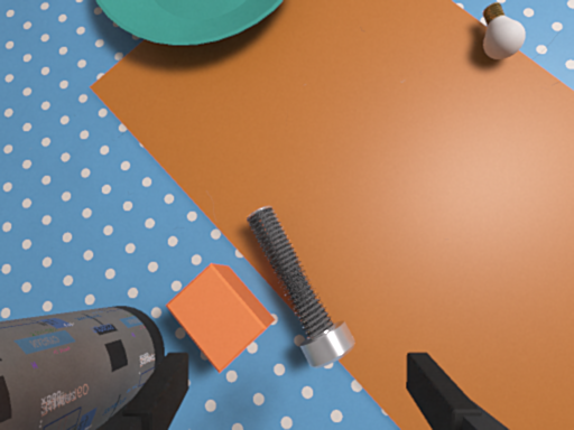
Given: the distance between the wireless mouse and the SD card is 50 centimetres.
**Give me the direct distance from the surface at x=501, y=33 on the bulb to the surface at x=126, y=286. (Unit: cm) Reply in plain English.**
Roughly 31.2 cm in a straight line.

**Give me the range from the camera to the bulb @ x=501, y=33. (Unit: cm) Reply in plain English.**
Maybe 22.5 cm.

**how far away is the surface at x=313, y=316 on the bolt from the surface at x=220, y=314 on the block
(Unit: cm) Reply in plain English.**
About 5.5 cm.

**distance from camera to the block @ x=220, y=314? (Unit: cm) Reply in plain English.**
Maybe 18.7 cm.

